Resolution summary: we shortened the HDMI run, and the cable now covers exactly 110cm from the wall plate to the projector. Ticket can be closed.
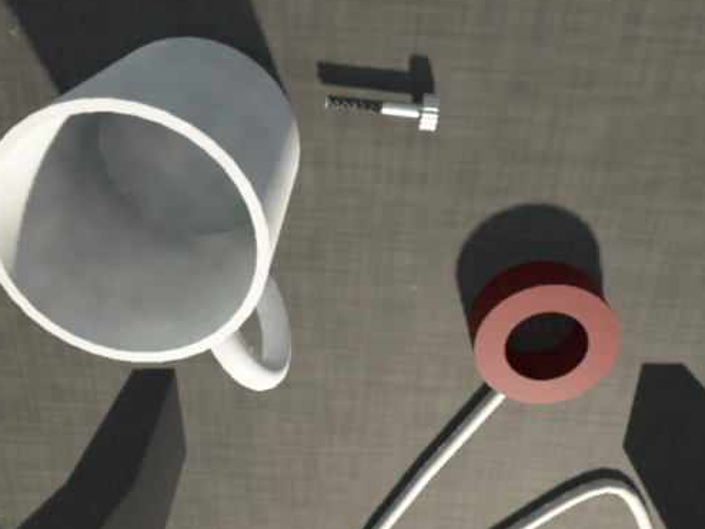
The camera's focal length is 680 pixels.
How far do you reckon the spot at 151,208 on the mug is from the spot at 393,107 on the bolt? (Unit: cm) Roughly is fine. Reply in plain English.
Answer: From the spot at 151,208 on the mug to the spot at 393,107 on the bolt it is 10cm.
